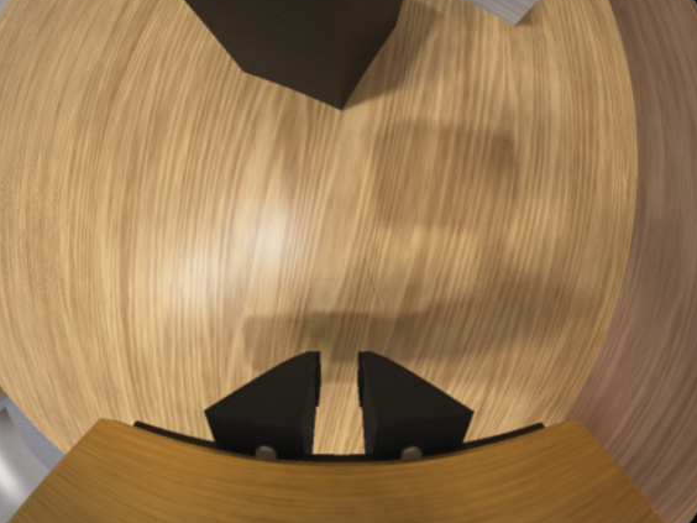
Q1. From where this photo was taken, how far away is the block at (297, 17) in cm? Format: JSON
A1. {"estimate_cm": 4.6}

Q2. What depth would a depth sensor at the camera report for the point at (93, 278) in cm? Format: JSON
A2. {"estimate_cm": 11.6}

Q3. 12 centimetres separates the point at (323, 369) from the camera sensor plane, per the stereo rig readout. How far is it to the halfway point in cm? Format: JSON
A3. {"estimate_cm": 6}

